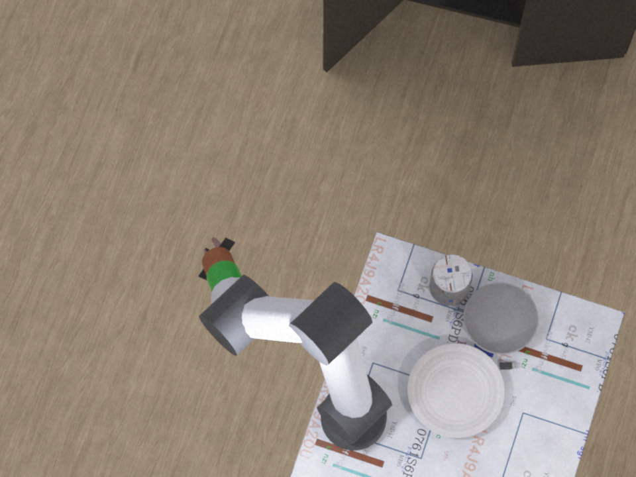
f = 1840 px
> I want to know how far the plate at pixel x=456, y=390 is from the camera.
about 3.84m
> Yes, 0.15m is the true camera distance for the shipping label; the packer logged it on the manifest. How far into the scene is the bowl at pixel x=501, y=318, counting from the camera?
about 3.89m
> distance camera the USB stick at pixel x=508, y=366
about 3.85m
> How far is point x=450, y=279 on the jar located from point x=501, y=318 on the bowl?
about 0.16m
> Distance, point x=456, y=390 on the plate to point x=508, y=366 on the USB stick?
about 0.12m
